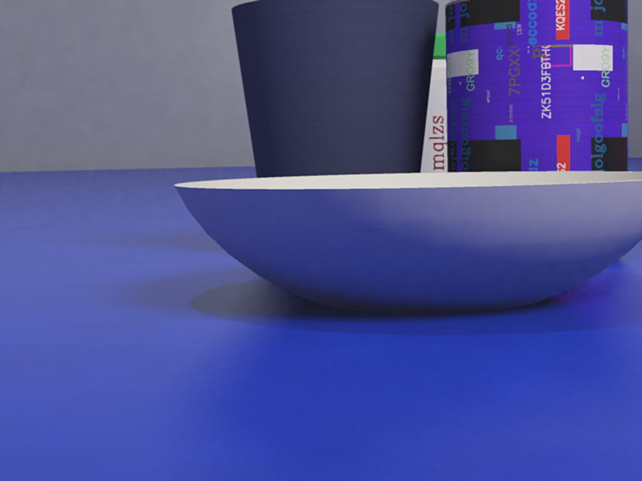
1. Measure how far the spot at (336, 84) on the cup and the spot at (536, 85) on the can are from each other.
0.082 metres
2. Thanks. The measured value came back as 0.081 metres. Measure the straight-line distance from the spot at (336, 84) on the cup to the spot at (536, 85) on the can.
0.081 metres
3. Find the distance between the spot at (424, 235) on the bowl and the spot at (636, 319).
0.064 metres
